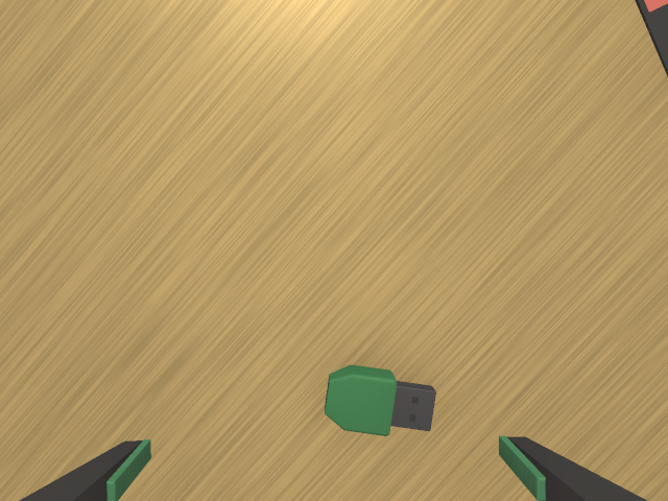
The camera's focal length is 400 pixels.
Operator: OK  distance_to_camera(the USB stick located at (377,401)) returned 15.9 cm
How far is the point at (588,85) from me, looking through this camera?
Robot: approx. 16.8 cm
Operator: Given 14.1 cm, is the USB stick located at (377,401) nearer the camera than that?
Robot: no
